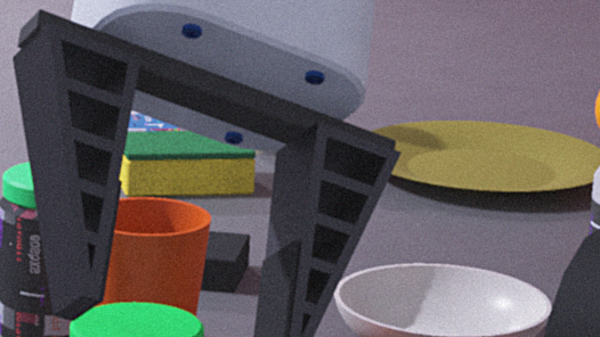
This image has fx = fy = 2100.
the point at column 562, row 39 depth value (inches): 92.3
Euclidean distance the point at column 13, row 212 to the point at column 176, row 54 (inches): 32.5
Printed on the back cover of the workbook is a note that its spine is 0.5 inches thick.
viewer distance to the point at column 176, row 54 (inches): 20.1
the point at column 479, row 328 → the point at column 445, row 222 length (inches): 10.1
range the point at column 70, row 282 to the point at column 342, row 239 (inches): 2.9
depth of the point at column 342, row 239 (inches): 20.4
